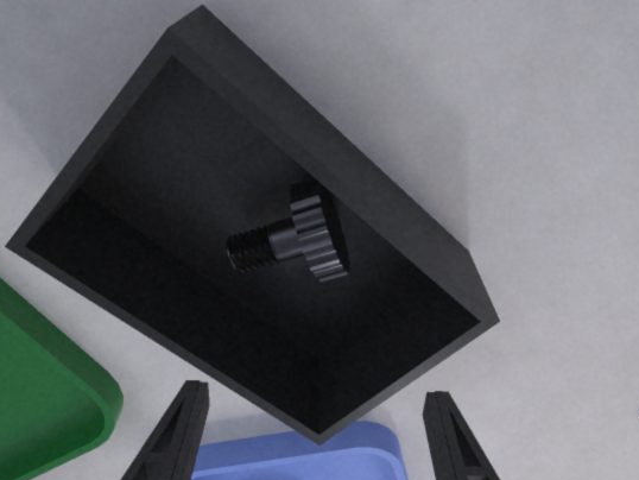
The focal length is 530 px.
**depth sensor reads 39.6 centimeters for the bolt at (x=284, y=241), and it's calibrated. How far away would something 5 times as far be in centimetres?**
That would be 198 cm.

